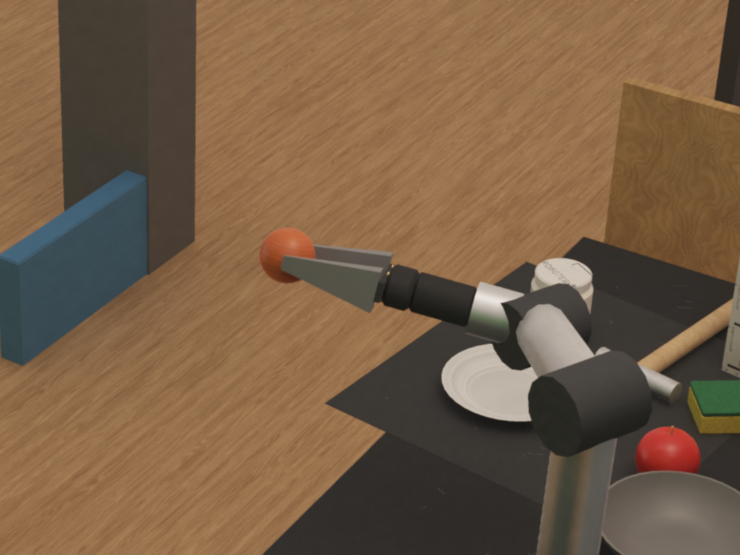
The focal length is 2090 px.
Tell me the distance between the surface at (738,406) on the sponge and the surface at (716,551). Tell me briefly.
Estimated: 0.24 meters.
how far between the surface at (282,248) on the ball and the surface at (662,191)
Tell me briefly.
My estimate is 0.88 meters.
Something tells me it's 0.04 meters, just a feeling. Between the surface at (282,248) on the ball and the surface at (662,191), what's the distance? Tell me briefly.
Close to 0.88 meters.
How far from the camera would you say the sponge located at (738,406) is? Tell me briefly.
Estimated at 2.4 meters.
